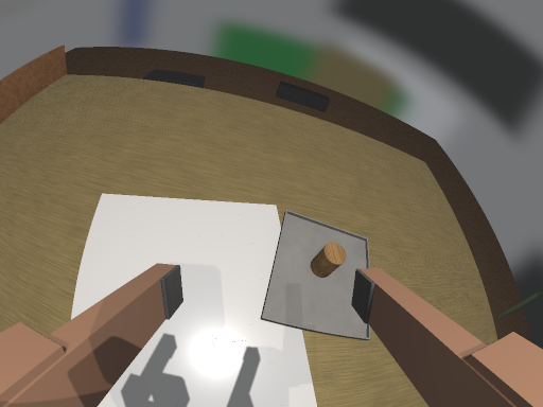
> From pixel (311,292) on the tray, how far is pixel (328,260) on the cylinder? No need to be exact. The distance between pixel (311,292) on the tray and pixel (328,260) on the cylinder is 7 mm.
I think there's been a mix-up: it looks like 7 centimetres, not 7 mm.
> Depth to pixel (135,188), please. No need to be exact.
42 centimetres
